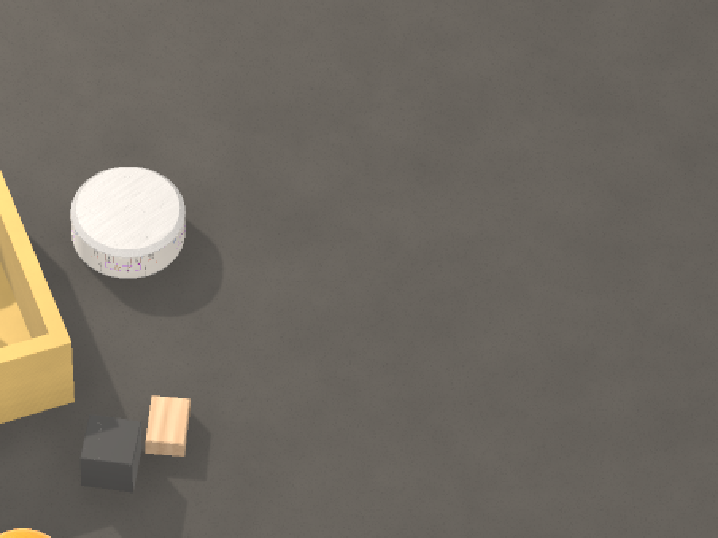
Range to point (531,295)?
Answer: 2.1 m
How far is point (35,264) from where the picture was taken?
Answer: 2 m
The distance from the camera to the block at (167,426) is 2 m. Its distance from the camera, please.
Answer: 2 m
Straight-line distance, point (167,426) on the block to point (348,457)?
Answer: 0.13 m
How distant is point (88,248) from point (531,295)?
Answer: 0.33 m
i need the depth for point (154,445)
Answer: 2 m
